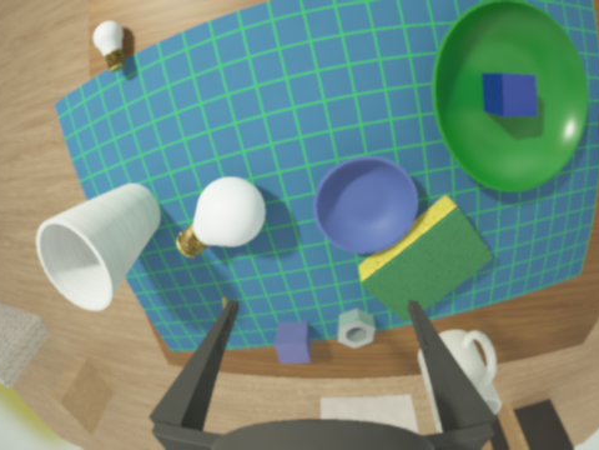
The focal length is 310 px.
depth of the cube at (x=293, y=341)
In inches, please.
12.2 inches

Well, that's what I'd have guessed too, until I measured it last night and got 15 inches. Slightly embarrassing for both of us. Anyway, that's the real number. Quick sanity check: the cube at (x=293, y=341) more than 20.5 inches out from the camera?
No

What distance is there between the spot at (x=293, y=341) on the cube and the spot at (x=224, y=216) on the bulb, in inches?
7.9 inches

